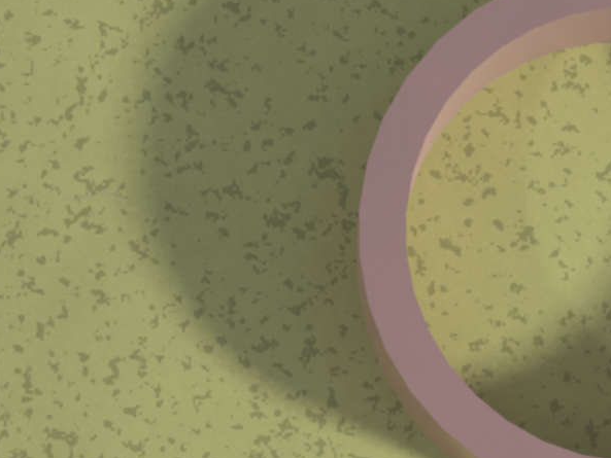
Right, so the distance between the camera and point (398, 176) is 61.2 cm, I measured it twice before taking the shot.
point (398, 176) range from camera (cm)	61.2
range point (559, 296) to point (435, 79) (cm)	5.7
